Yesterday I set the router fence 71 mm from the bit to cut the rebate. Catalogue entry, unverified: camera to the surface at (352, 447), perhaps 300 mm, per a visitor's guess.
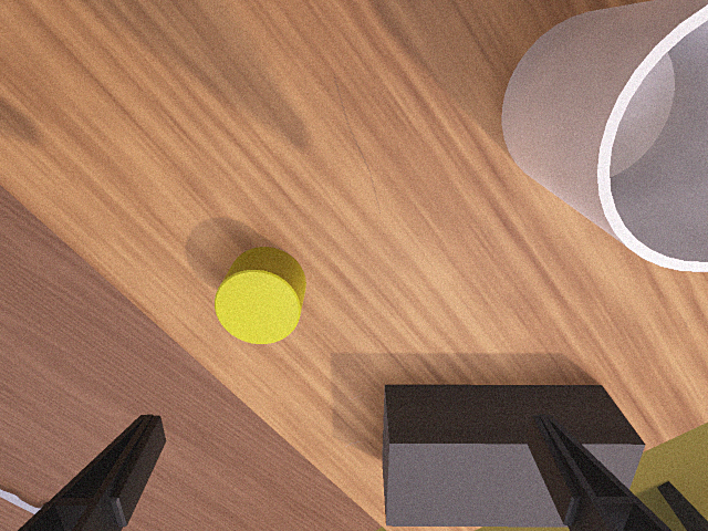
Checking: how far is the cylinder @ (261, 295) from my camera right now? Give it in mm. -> approximately 201 mm
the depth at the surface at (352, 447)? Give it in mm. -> approximately 276 mm
